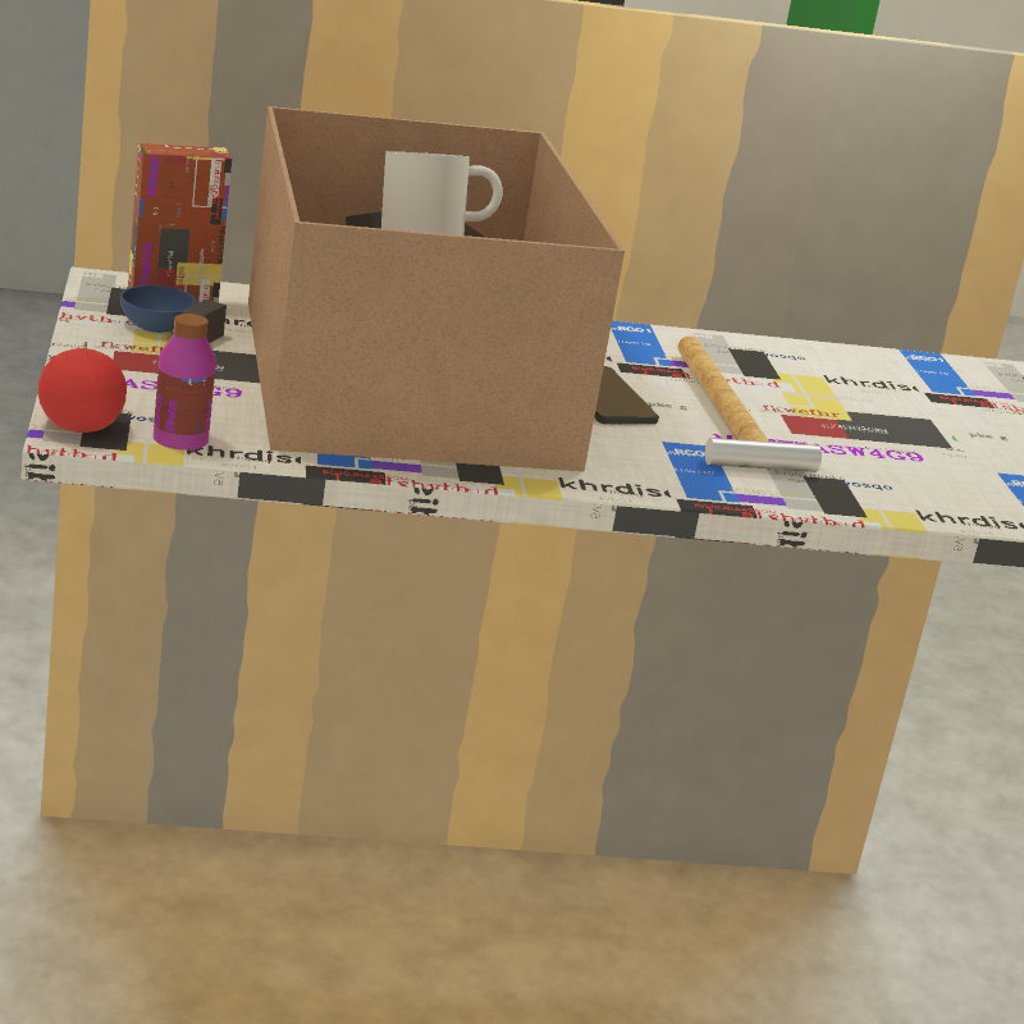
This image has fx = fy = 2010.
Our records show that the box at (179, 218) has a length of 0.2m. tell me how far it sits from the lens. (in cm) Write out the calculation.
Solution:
True size ≈ 20.0 cm (given)
Opposite edges: (175, 286), (185, 146)
Size in pixels = sqrt((185 - 175)^2 + (286 - 146)^2) = 140 px
Distance from the camera = focal length * true size / size in pixels = 2010 * 20.0 / 140 = 287.1 cm
